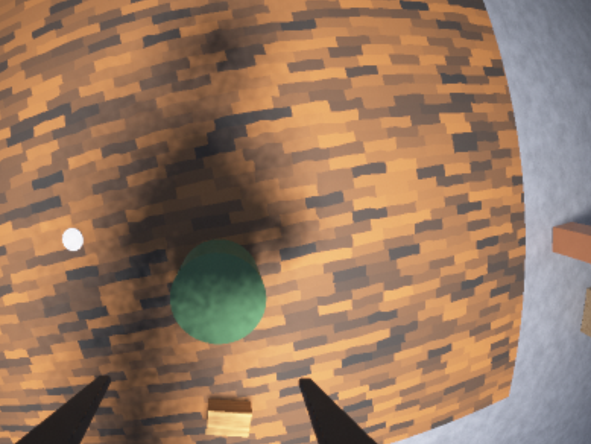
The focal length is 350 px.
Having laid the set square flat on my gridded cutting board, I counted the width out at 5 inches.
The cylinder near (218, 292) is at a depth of 8 inches.
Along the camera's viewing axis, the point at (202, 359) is 11 inches out.
